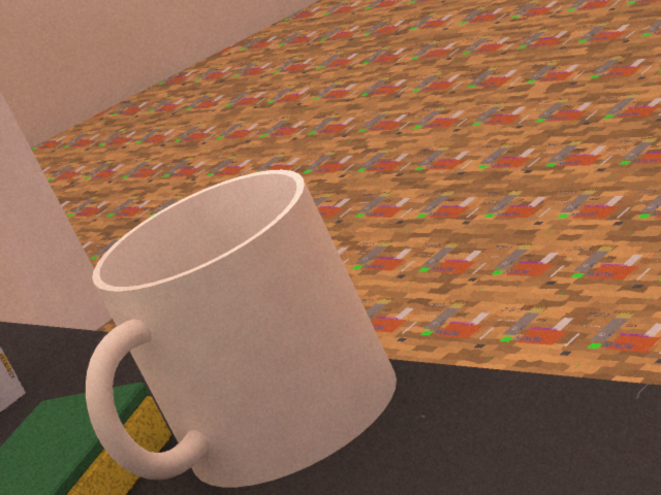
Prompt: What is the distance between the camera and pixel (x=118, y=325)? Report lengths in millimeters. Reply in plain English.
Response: The camera is 683 mm from pixel (x=118, y=325).

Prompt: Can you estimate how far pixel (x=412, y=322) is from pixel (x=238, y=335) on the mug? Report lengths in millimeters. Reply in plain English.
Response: Roughly 1811 mm.

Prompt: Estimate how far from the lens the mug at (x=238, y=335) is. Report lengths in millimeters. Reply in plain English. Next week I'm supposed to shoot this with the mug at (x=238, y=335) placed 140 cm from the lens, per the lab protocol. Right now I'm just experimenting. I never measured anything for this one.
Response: Roughly 658 mm from the viewpoint.

